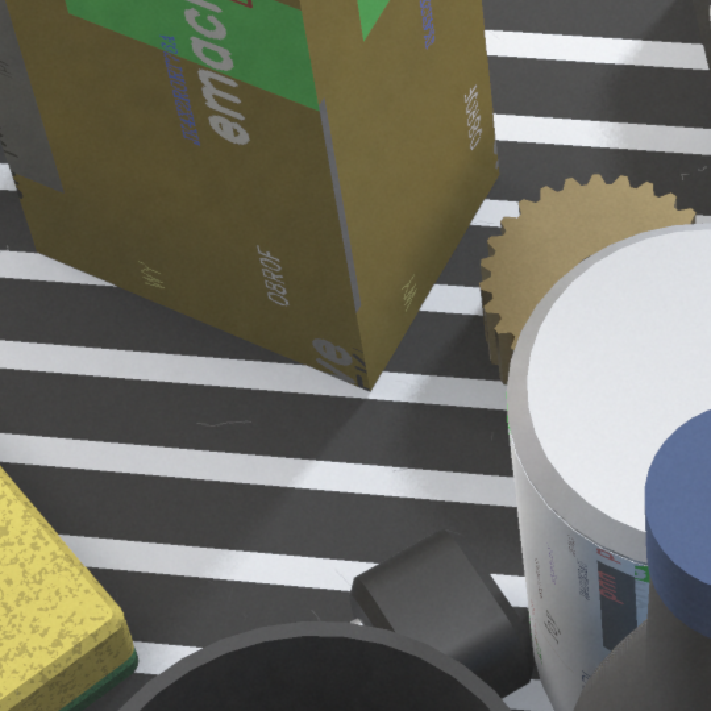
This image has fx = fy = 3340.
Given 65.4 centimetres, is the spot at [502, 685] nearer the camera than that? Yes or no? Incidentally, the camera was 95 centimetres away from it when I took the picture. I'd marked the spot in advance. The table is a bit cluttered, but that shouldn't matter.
No
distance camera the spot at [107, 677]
About 97.5 centimetres
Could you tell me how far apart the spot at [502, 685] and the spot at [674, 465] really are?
About 31.6 centimetres
